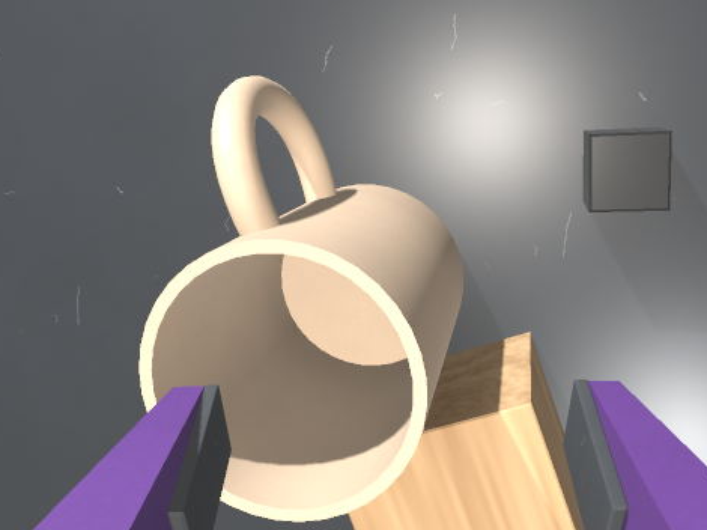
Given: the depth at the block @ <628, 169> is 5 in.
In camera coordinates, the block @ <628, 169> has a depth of 5 in.
